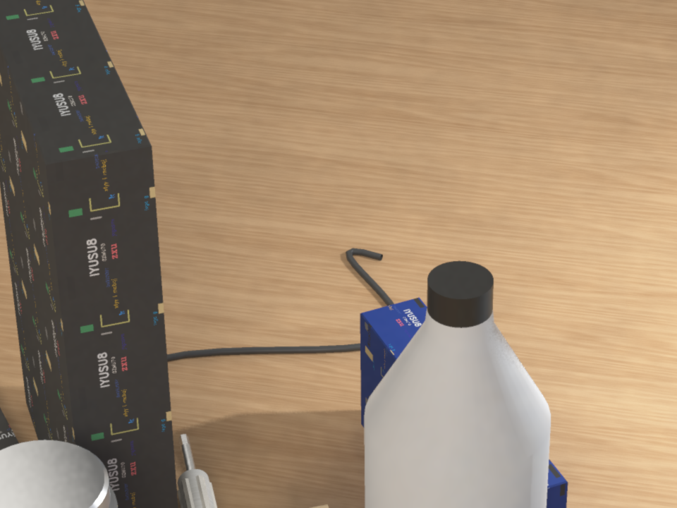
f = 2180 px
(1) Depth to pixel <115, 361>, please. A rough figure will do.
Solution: The camera is 116cm from pixel <115, 361>.
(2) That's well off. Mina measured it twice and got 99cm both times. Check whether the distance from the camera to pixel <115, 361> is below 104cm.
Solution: Yes
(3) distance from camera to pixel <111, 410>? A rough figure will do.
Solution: That's 100cm.
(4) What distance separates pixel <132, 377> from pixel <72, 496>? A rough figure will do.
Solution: I get 7cm.
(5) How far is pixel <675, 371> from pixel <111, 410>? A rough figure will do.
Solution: I get 36cm.
